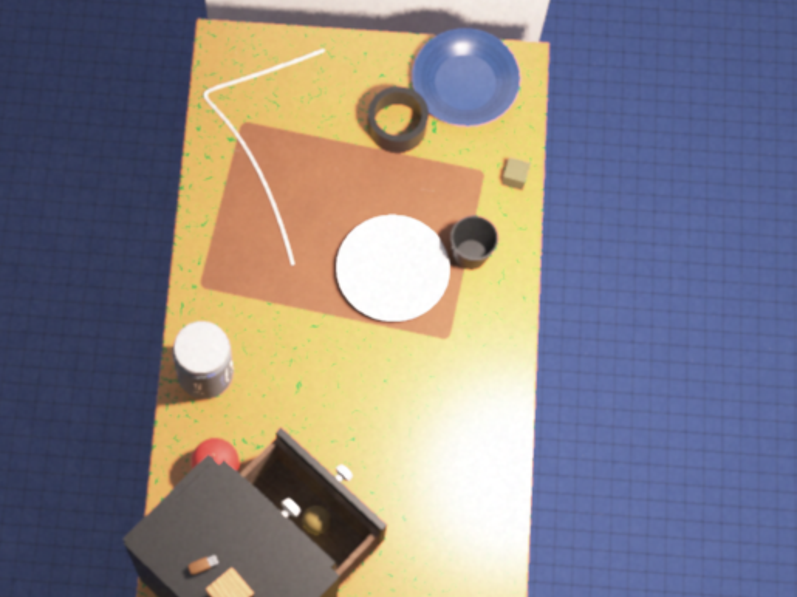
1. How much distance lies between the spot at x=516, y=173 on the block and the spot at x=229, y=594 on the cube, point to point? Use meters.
0.89 m
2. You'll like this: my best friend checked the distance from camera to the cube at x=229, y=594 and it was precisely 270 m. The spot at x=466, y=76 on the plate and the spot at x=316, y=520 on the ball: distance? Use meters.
0.8 m
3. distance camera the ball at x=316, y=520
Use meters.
2.8 m
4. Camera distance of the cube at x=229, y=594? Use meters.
It looks closer to 2.51 m, so I'd double-check that 270 m.
